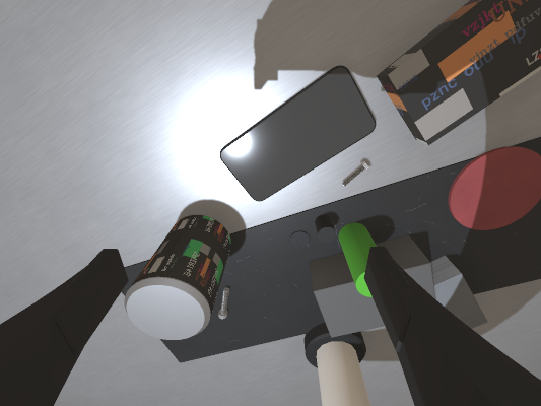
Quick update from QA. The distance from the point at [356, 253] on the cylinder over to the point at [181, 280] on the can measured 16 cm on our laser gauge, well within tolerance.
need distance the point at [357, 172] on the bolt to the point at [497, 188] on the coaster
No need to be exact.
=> about 15 cm
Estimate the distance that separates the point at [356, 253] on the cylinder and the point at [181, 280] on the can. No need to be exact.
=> 16 cm
